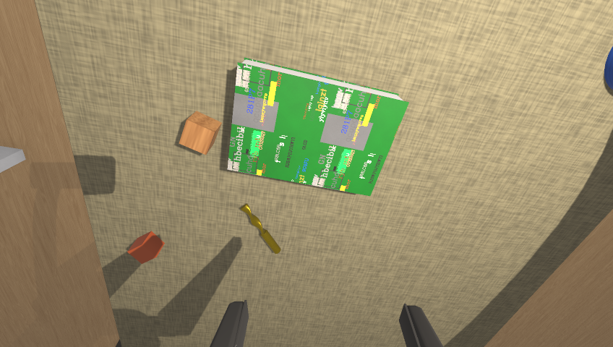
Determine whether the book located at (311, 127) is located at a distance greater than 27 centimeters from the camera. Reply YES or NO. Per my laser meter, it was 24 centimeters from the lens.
NO
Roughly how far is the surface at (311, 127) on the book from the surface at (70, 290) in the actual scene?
approximately 202 centimeters
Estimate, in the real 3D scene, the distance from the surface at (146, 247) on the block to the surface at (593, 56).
approximately 48 centimeters
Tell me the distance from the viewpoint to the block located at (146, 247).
approximately 32 centimeters
